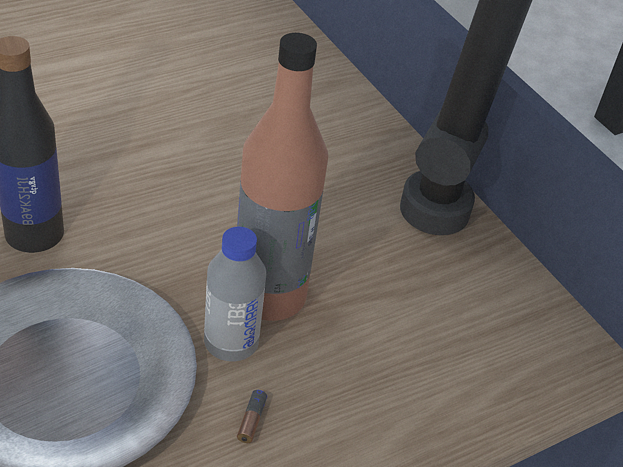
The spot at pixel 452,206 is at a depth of 108.6 cm.
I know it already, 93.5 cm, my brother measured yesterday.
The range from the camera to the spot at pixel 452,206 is 93.5 cm.
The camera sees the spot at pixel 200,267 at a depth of 88.7 cm.
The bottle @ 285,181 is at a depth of 74 cm.
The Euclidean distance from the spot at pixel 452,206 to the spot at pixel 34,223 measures 37.8 cm.
